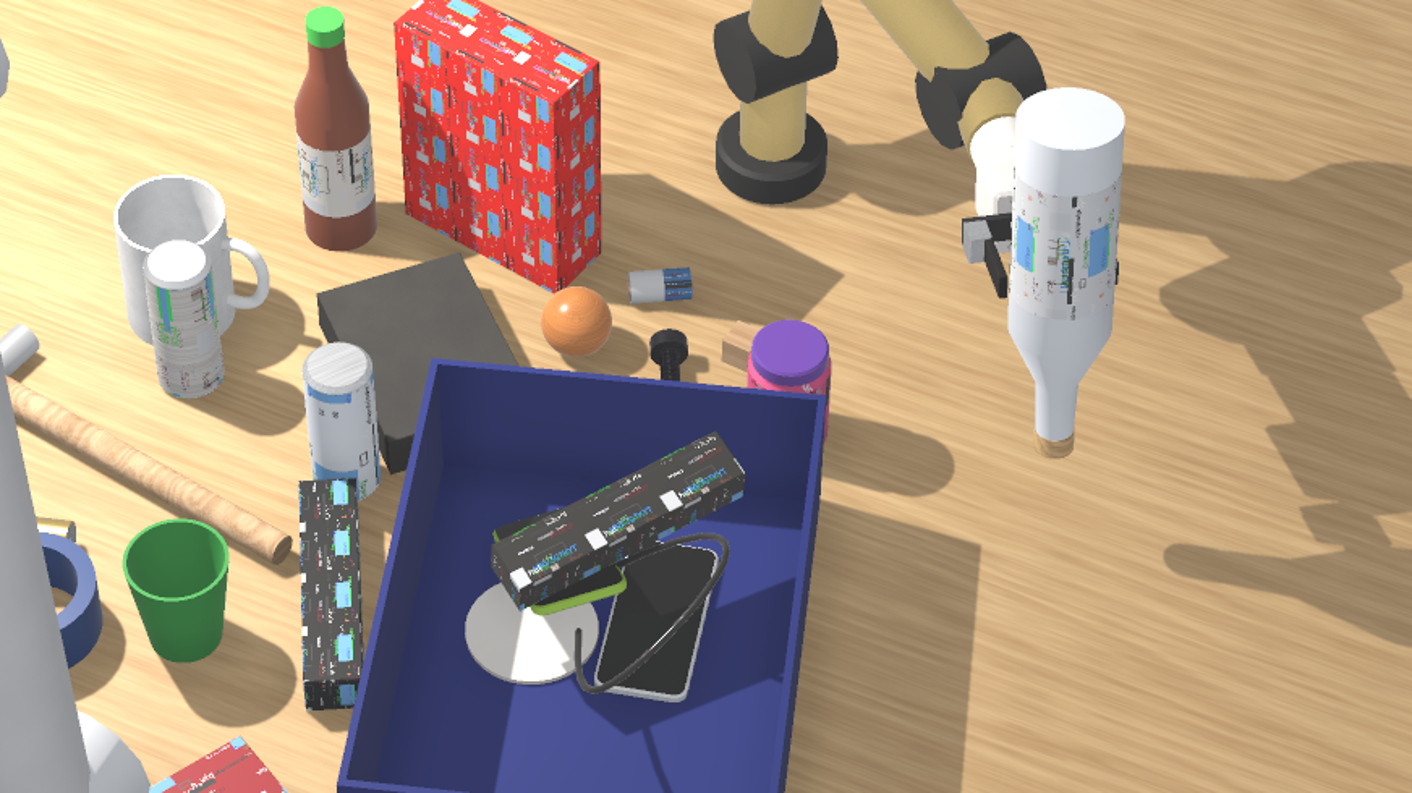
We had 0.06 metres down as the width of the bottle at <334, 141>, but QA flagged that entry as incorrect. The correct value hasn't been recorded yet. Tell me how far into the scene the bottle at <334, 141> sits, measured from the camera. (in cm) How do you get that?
Physical size: about 6.0 cm
Edges: (296, 131), (370, 125)
Size in pixels = sqrt((370 - 296)^2 + (131 - 125)^2) = 74 px
Focal length: about 3700 px
Depth = focal length * physical size / size in pixels = 3700 * 6.0 / 74 = 300.0 cm
